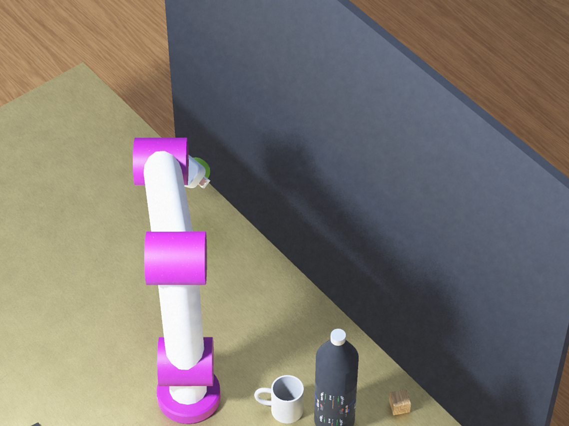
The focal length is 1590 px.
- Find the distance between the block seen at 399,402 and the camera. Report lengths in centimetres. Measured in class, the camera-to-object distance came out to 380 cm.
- 380 cm
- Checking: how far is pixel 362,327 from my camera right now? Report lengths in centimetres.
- 472 cm
